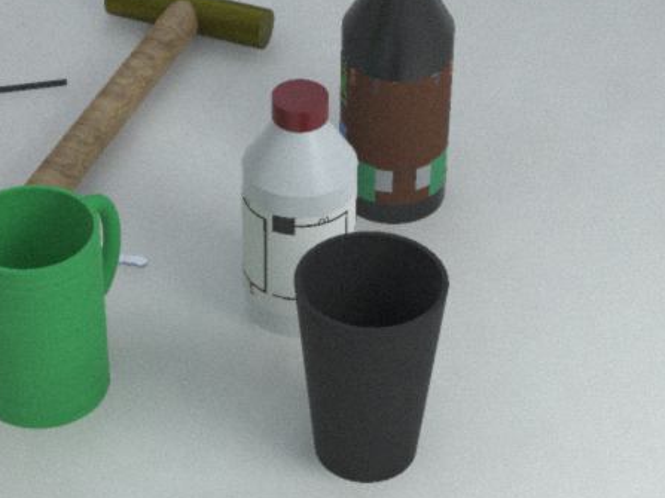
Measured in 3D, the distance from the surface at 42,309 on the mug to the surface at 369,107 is 0.242 m.
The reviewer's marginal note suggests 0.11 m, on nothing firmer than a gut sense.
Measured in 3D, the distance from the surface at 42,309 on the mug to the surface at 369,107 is 0.242 m.
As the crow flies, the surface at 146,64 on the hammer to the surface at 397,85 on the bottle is 0.211 m.
